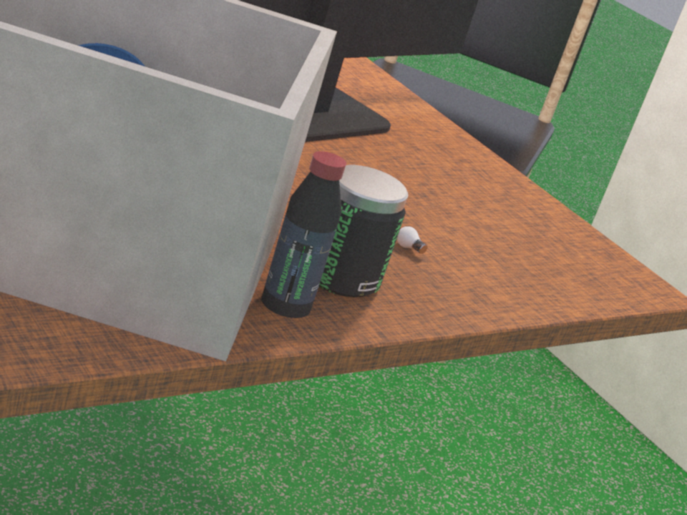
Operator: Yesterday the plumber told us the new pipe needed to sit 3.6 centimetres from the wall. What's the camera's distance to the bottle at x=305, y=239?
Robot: About 102.8 centimetres.
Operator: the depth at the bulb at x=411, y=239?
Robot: About 124.7 centimetres.
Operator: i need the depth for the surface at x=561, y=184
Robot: About 368.8 centimetres.
